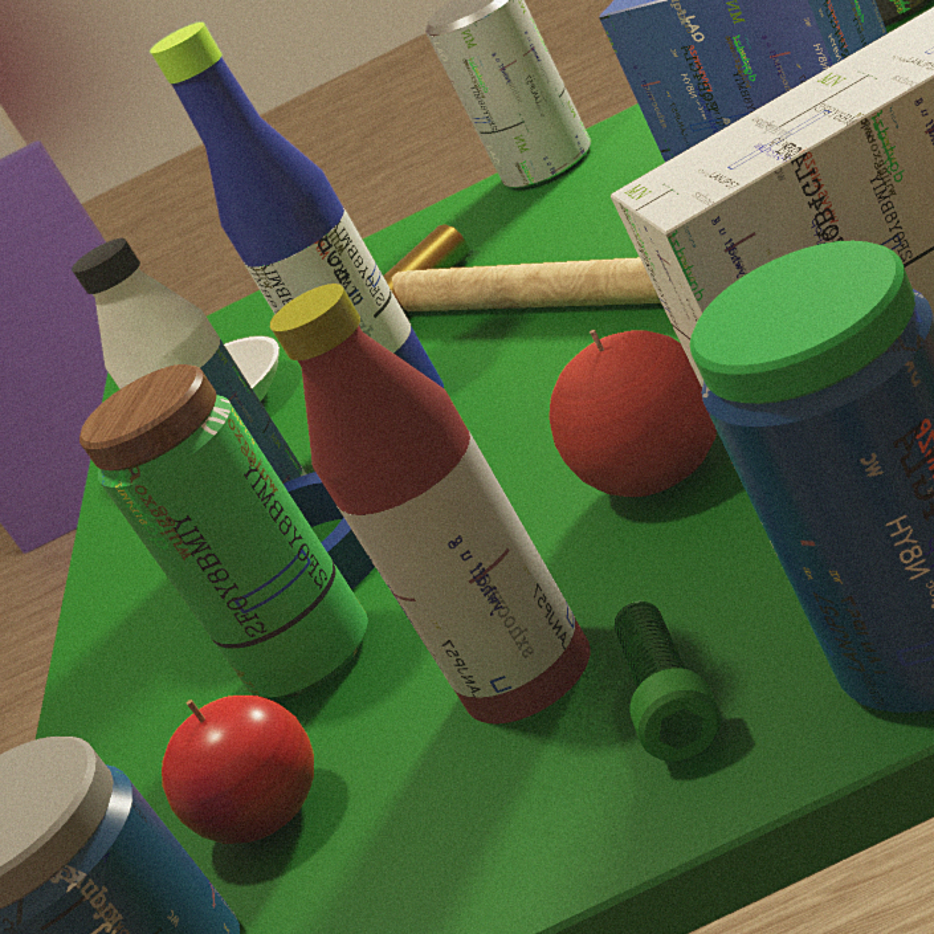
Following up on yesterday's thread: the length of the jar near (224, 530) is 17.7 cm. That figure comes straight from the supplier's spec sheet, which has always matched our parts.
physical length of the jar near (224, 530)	17.7 cm
